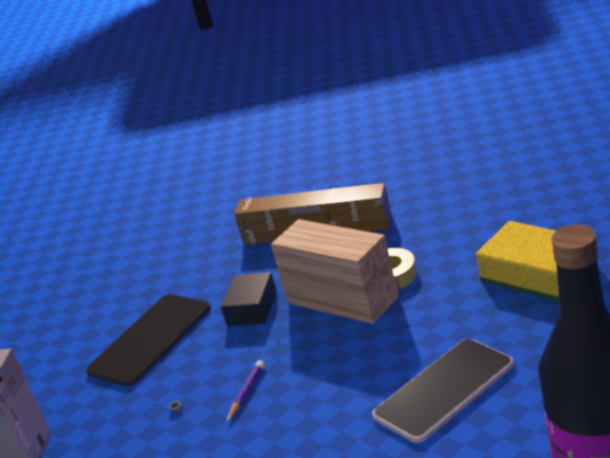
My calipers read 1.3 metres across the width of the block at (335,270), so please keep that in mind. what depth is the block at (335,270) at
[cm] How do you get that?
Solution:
1.3 metres can't be right, so I'll go by the picture.
Actual size ~ 9.9 cm
Edge pixels: (326, 311), (343, 227)
Size in the image = sqrt((343 - 326)**2 + (311 - 227)**2) = 86 px
Focal length ~ 1130 px
Distance = focal length * actual size / size in the image = 1130 * 9.9 / 86 = 130.1 cm
